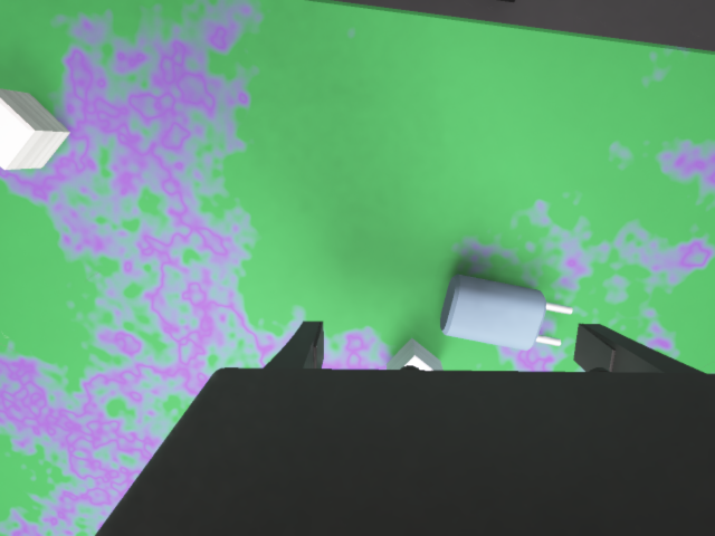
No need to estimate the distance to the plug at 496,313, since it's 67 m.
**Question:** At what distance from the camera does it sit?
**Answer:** I think there's been a mix-up: it looks like 0.214 m, not 67 m.

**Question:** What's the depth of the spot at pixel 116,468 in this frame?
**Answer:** 0.279 m

